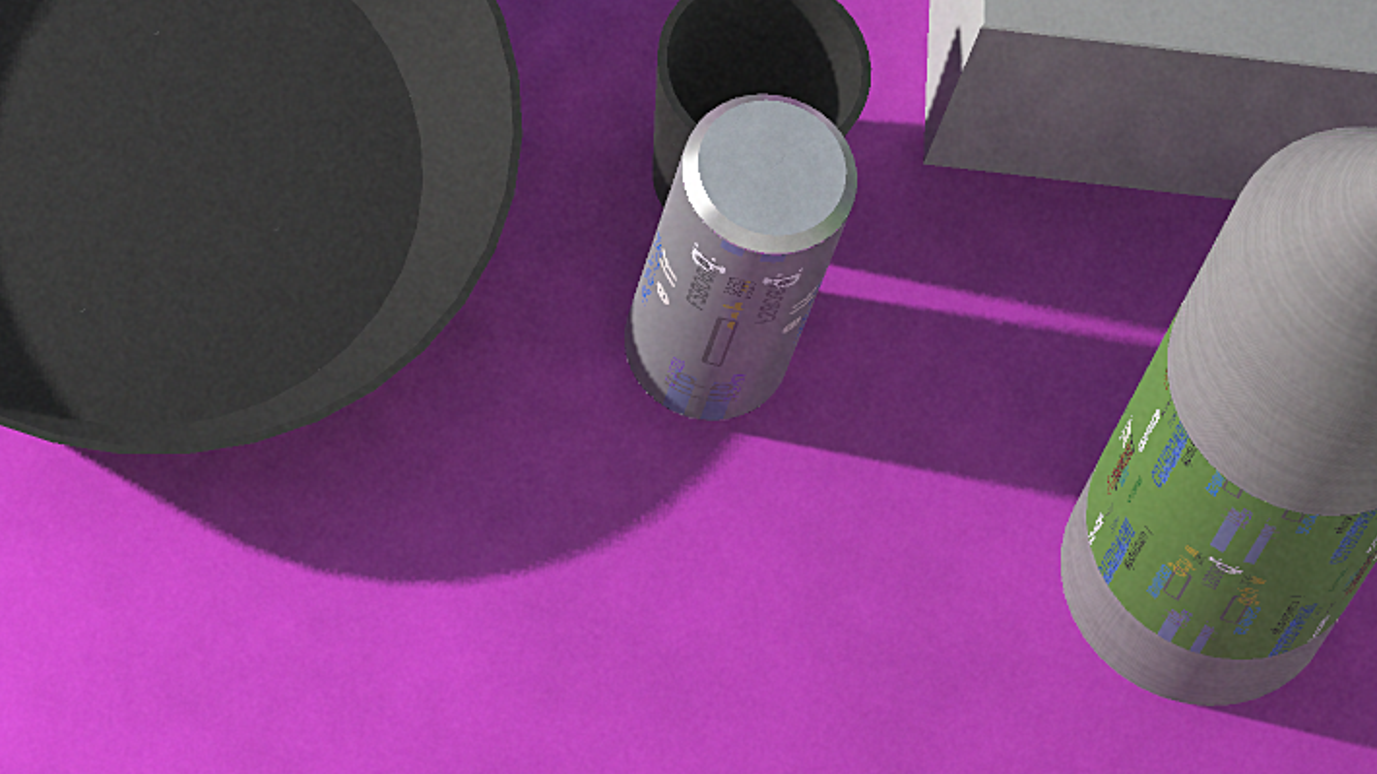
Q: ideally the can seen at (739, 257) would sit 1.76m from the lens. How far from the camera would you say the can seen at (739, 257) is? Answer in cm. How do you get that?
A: Real span ≈ 5.2 cm
Edges: (658, 225), (818, 289)
Span in the image = sqrt((818 - 658)^2 + (289 - 225)^2) = 172 px
Focal length ≈ 6190 px
Depth = focal length * real span / span in the image = 6190 * 5.2 / 172 = 187.1 cm
